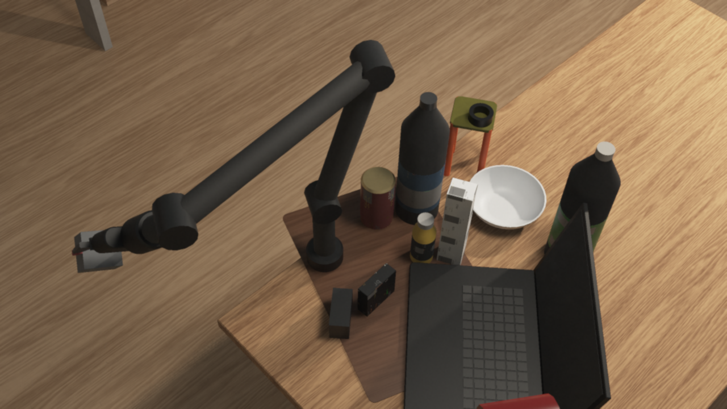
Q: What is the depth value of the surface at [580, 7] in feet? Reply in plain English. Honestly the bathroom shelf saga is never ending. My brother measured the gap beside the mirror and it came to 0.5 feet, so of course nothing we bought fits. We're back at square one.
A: About 10 feet.
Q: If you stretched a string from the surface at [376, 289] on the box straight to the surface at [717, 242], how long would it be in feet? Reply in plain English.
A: The distance is about 2.3 feet.
